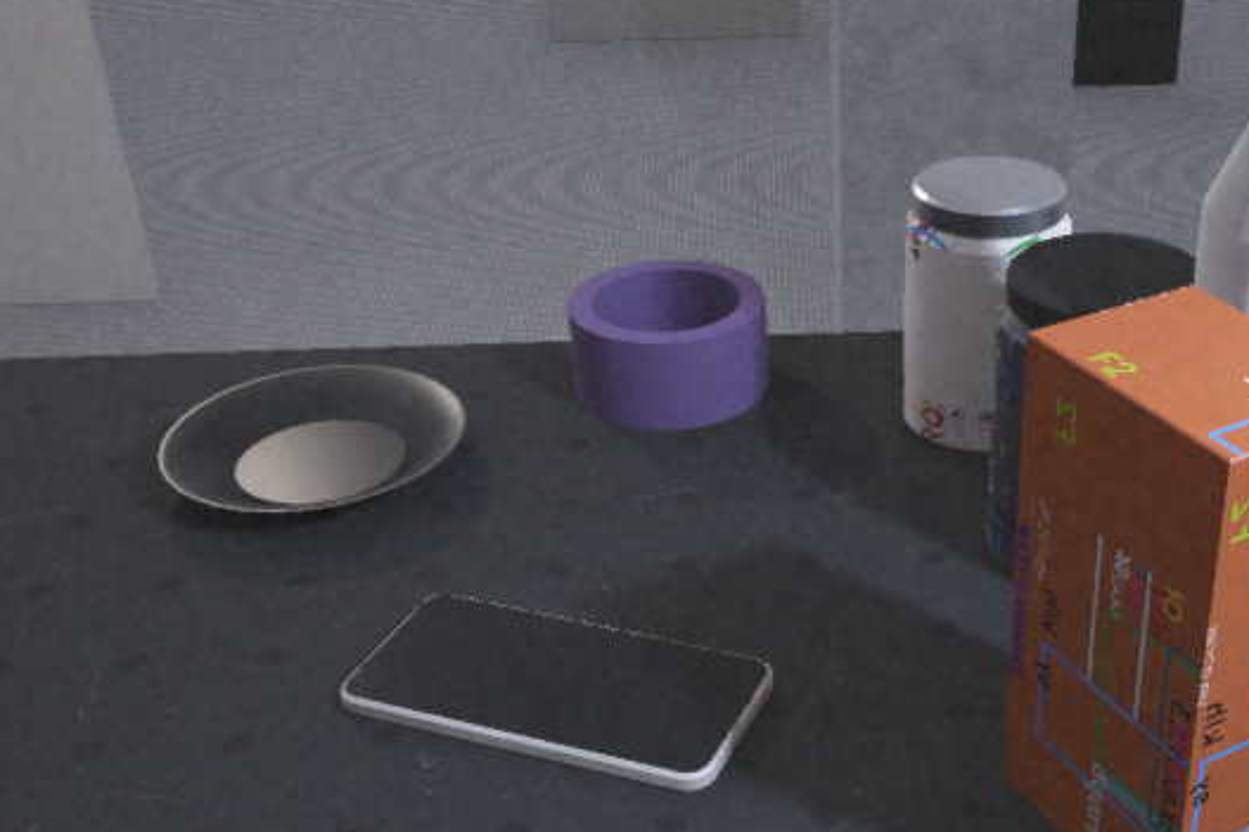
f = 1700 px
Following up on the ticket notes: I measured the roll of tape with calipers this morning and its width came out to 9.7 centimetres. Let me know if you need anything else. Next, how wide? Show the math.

True size = 9.7 cm (as stated)
Answer: 9.7 cm
